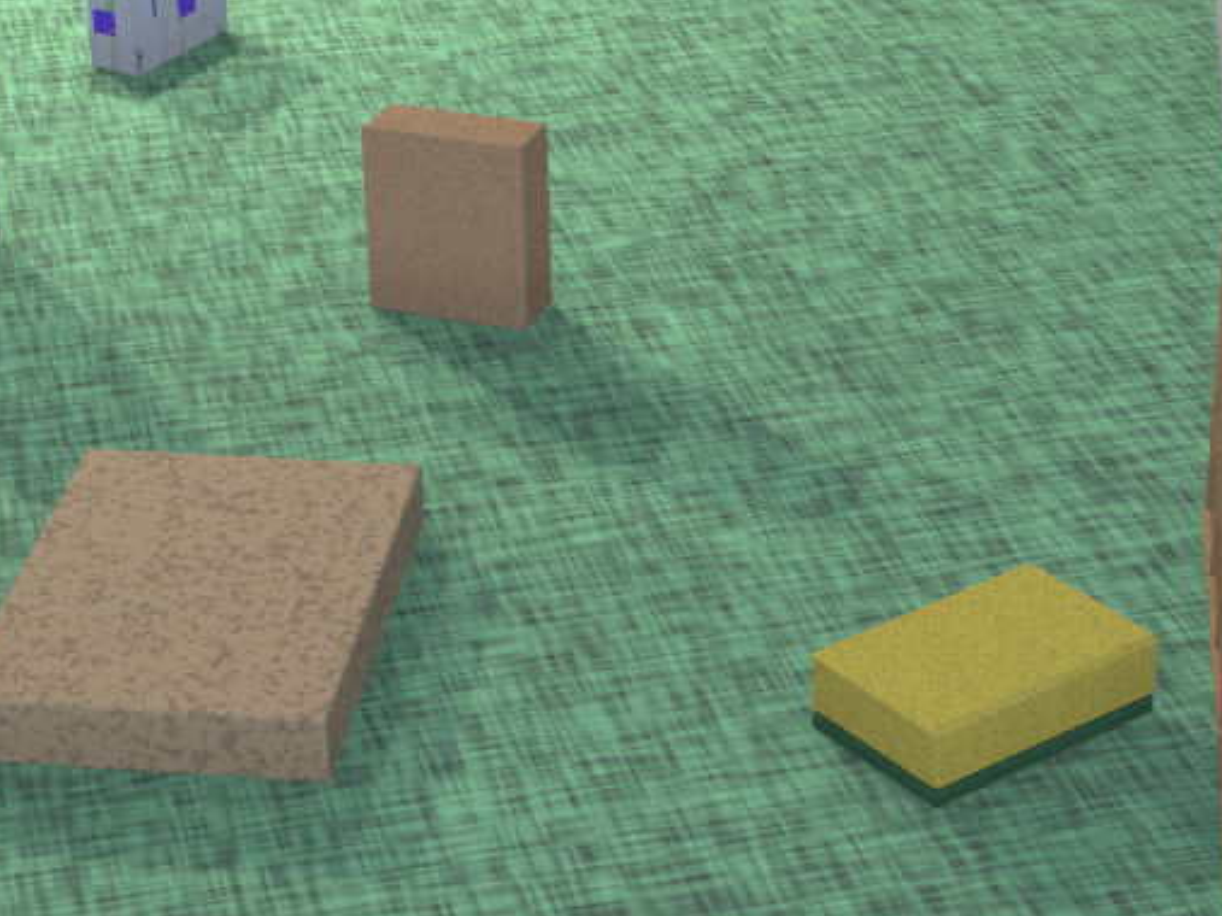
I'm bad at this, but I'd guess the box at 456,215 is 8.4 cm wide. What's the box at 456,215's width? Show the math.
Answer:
Depth ≈ 138.9 cm
Endpoints: (366, 219), (547, 214)
Size in the image = √((547 − 366)² + (219 − 214)²) = 181 px
Focal length ≈ 3560 px
Real size = depth × size in the image / focal length = 138.9 × 181 / 3560 = 7.1 cm
